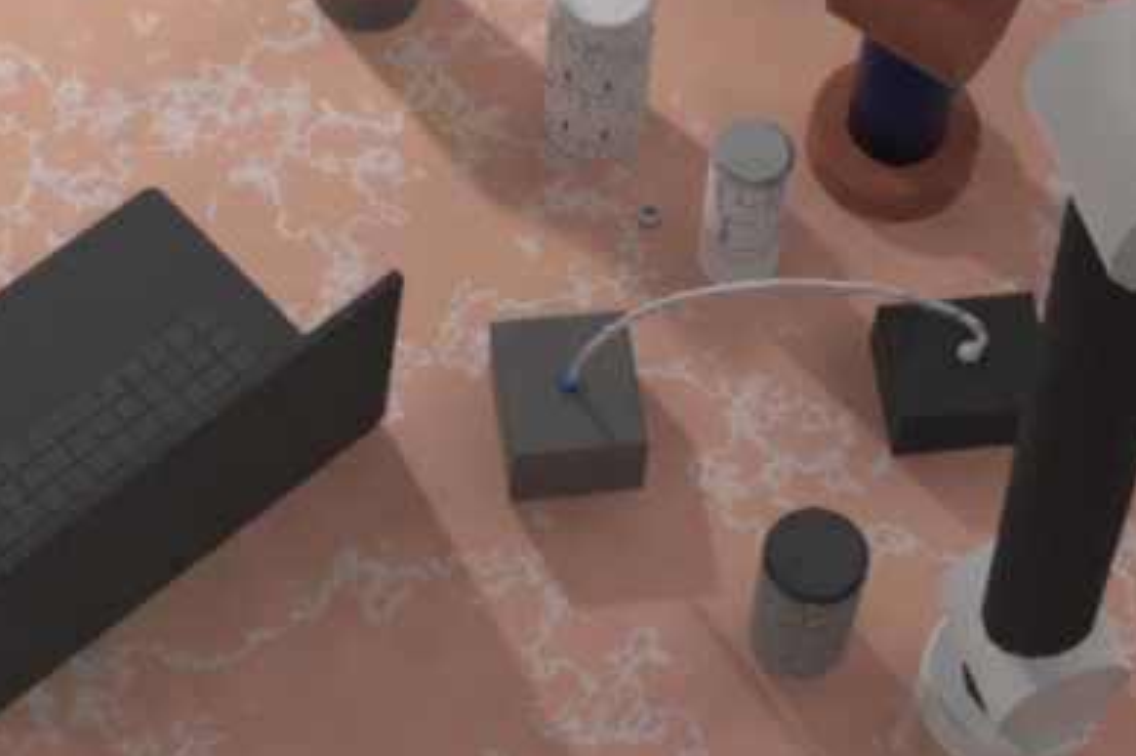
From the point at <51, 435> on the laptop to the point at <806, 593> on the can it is 0.5 meters.
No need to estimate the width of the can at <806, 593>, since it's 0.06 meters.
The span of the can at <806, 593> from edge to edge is 0.06 meters.
